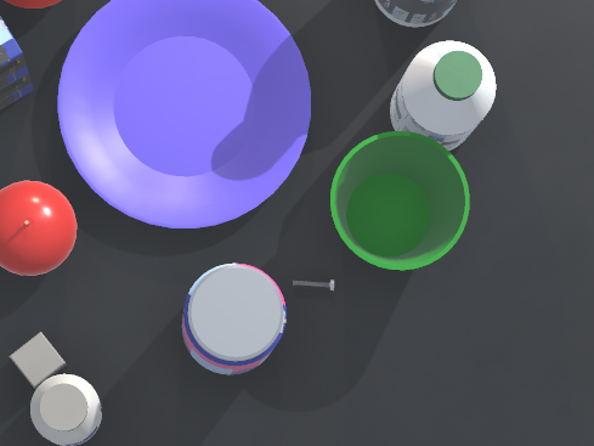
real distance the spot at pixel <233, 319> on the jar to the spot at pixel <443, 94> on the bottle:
0.6 feet
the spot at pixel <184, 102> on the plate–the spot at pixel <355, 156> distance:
0.5 feet
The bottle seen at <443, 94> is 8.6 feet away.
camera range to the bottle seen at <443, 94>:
8.6 feet
